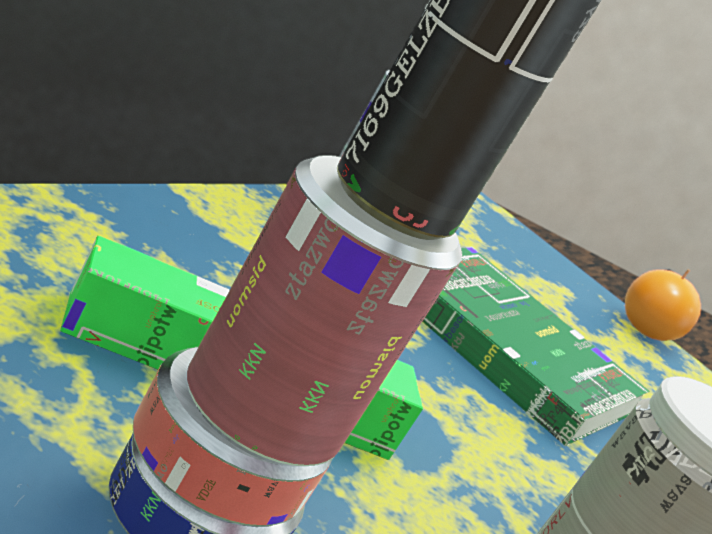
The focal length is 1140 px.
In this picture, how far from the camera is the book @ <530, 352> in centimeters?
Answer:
About 82.5 centimetres from the camera.
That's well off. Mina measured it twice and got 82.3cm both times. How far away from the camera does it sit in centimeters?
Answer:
That's 82.3 centimetres.
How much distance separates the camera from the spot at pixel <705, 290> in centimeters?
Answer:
438.2 centimetres.
